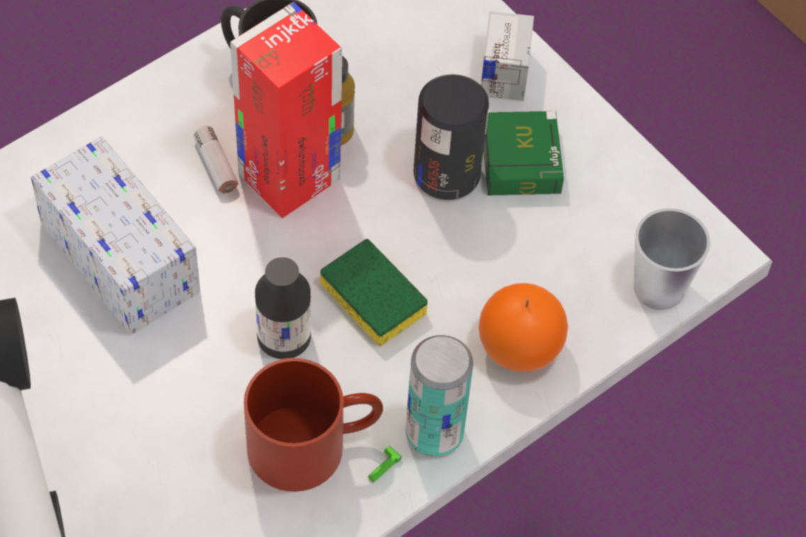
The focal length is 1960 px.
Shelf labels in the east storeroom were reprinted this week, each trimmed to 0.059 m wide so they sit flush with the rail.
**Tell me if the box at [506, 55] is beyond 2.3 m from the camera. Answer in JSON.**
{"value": false}

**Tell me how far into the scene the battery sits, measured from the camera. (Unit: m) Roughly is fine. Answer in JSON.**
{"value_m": 1.9}

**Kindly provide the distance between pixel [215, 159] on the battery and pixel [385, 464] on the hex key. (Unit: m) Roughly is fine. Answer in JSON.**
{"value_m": 0.4}

